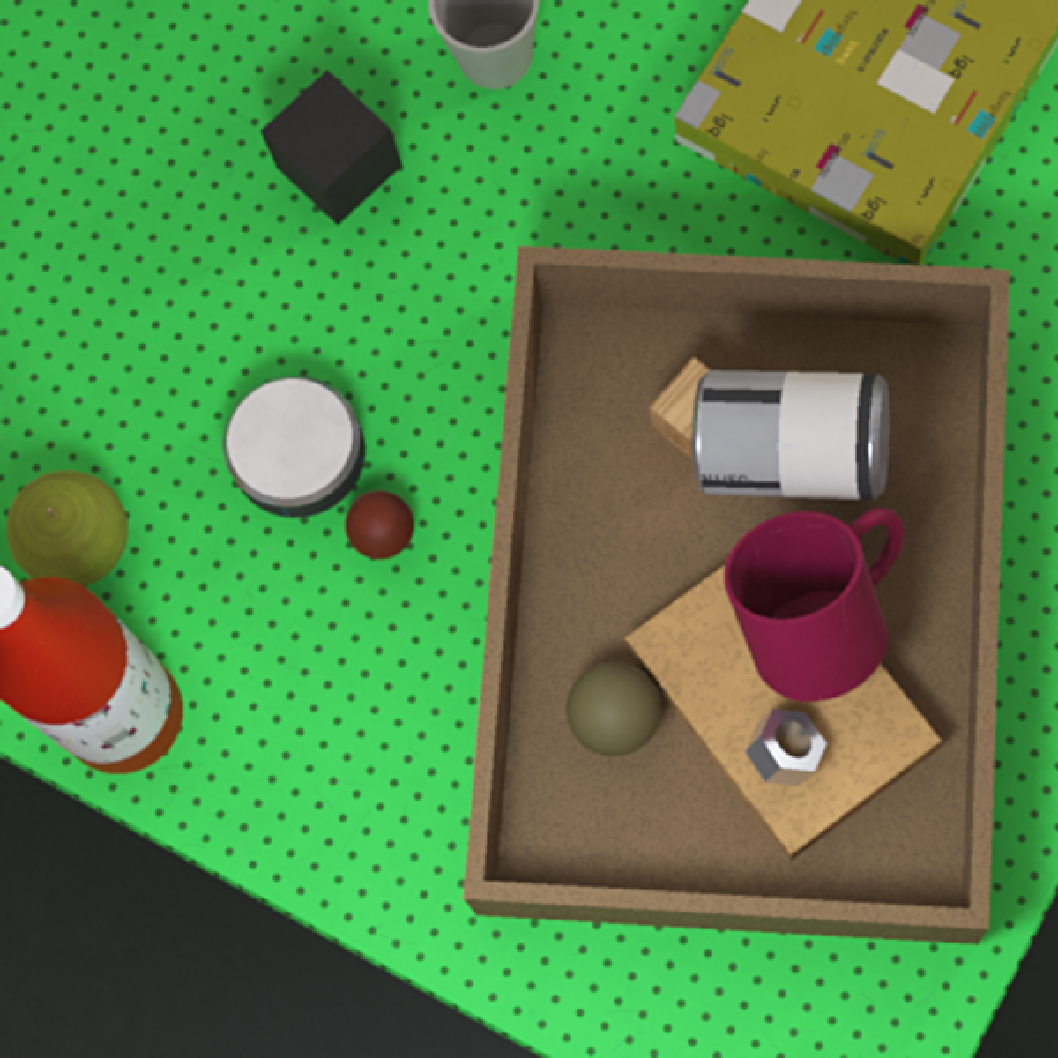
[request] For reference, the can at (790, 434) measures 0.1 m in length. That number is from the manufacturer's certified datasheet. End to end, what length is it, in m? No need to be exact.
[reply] 0.1 m
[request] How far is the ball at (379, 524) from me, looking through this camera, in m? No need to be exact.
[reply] About 1.4 m
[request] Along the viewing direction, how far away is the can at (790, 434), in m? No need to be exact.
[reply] About 1.4 m
